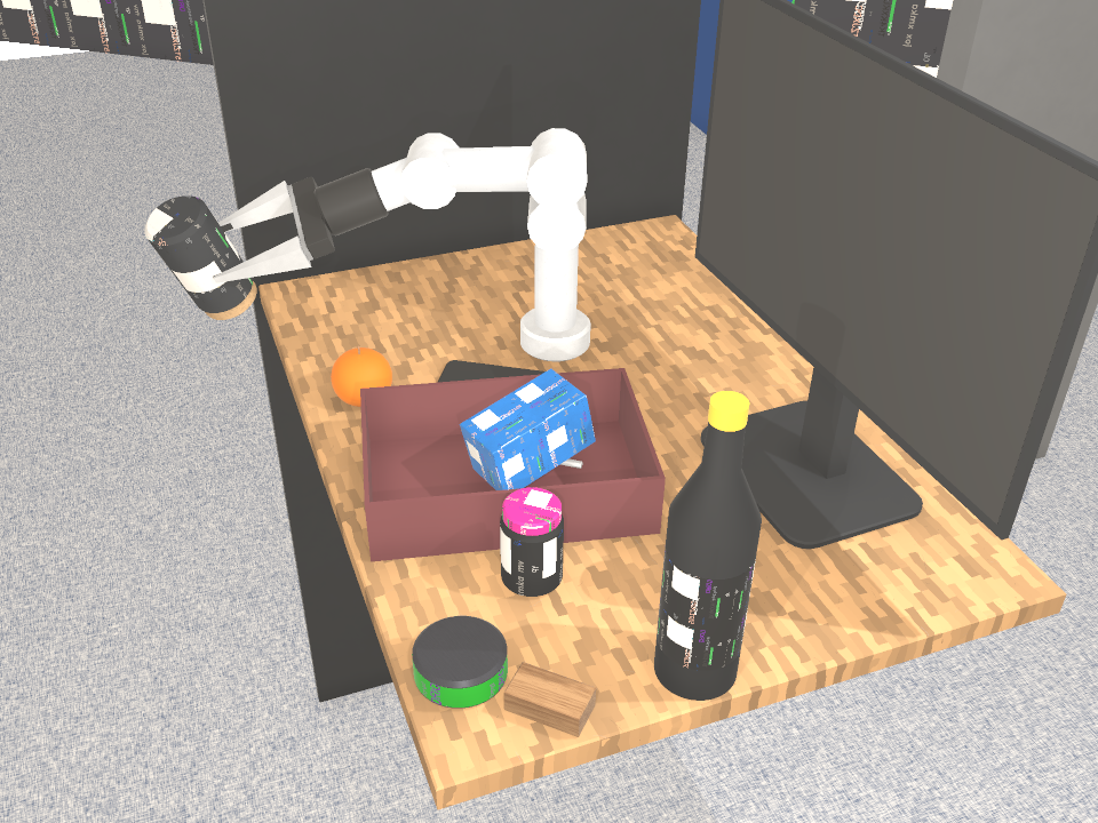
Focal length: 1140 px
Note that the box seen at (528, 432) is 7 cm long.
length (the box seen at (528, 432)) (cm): 7
